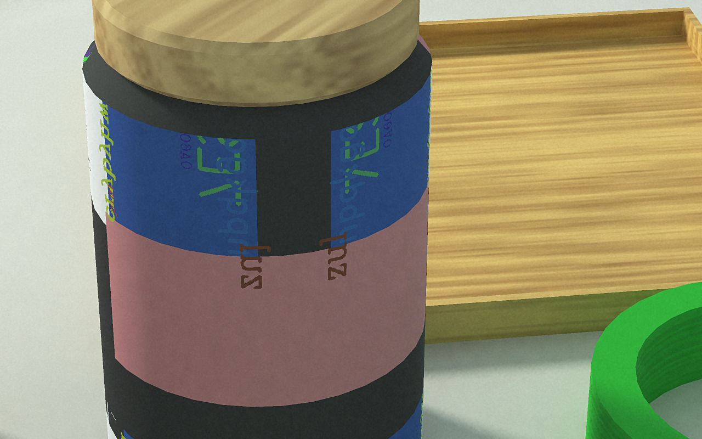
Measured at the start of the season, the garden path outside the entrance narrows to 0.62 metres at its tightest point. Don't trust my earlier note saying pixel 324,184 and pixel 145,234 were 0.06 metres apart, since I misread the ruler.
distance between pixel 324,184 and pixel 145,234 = 0.04 metres
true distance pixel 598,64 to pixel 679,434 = 0.25 metres
